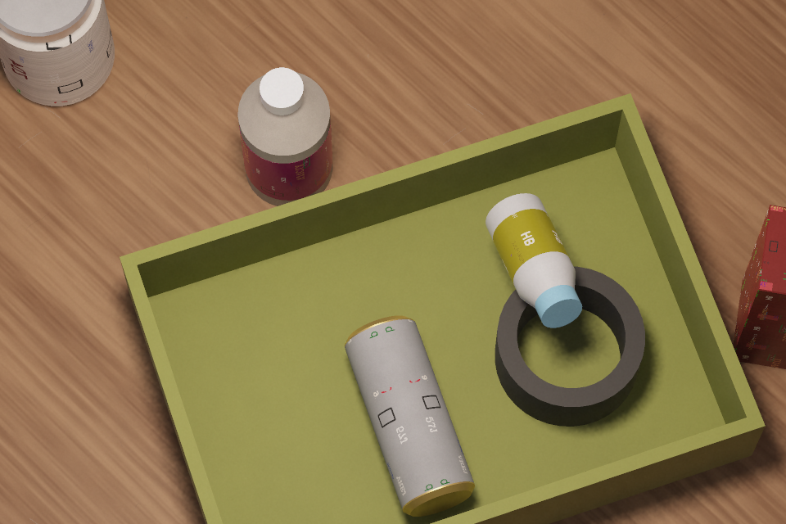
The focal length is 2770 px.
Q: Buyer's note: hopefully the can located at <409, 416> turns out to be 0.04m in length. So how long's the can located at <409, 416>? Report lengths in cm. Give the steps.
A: Distance from the camera: about 192.3 cm
Edges: (374, 320), (443, 510)
Size in pixels = sqrt((443 - 374)^2 + (510 - 320)^2) = 202 px
Actual size = distance from the camera * size in pixels / focal length = 192.3 * 202 / 2770 = 14.0 cm
